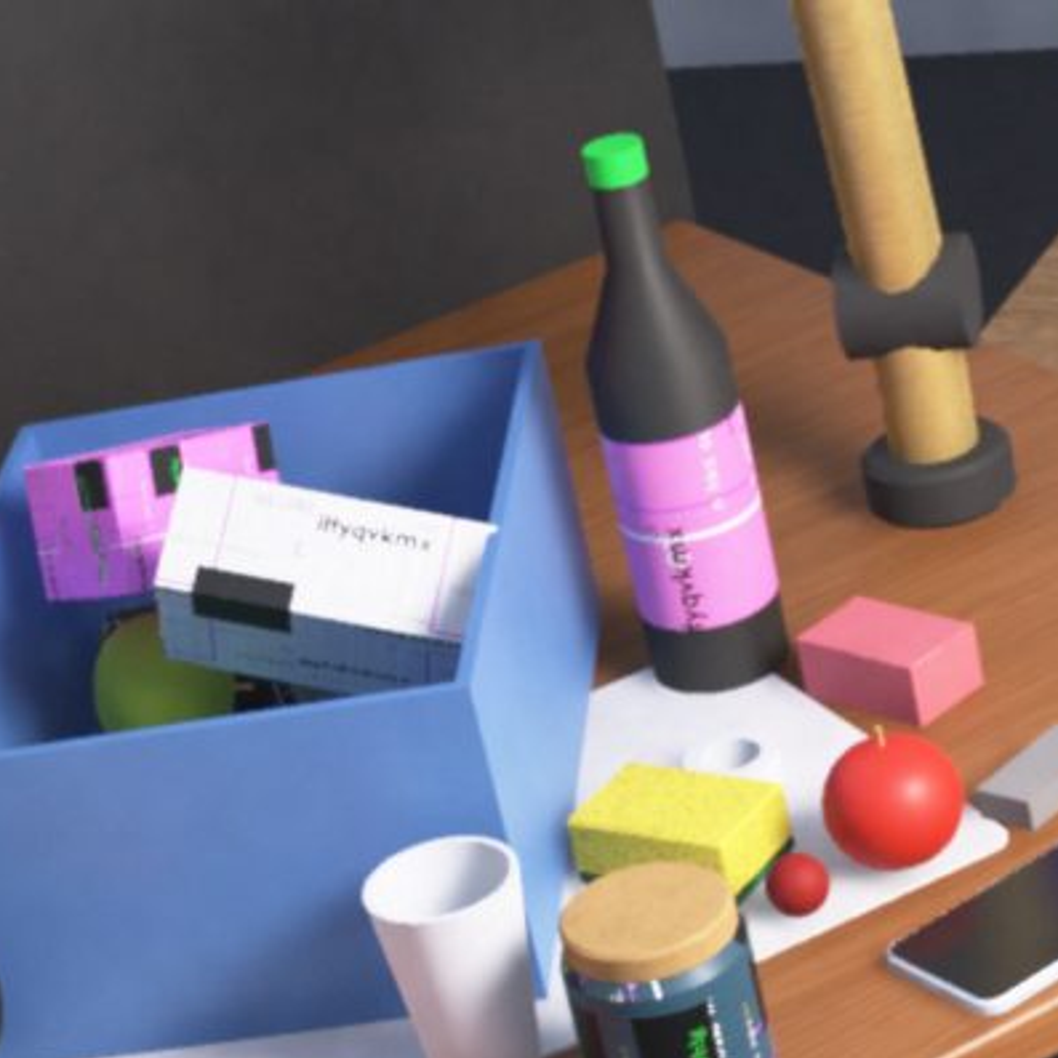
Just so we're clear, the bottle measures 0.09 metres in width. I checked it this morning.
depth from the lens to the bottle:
2.24 metres
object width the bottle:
0.09 metres
